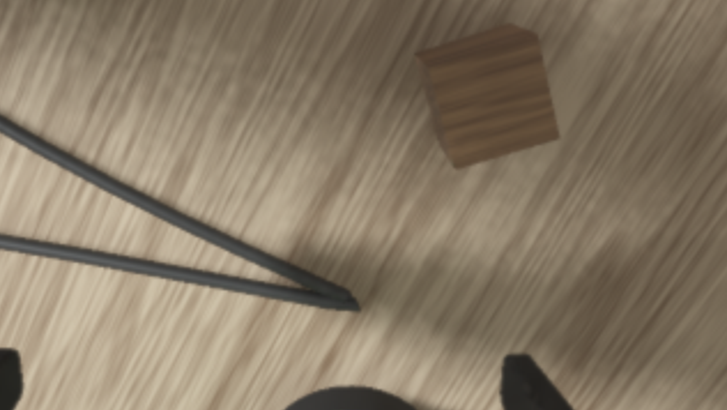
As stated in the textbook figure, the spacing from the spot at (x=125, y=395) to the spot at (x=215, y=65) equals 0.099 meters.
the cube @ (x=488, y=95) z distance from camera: 0.176 meters.
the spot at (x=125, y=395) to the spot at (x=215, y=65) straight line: 0.099 meters.
